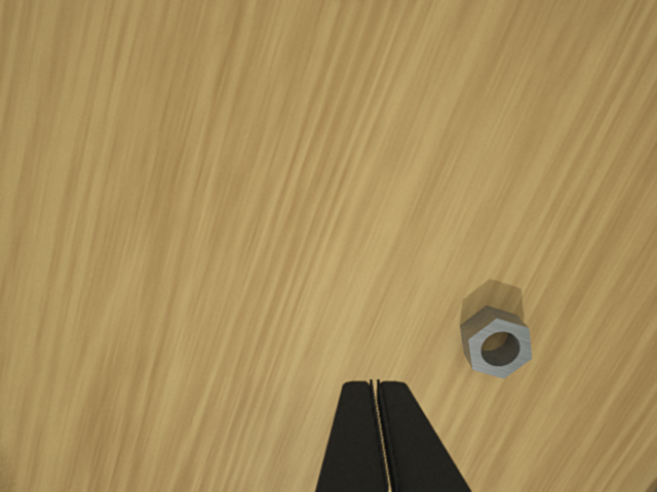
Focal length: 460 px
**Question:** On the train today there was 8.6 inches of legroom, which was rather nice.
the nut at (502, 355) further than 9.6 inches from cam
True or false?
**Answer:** False

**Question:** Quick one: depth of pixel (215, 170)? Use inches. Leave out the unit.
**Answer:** 7.4

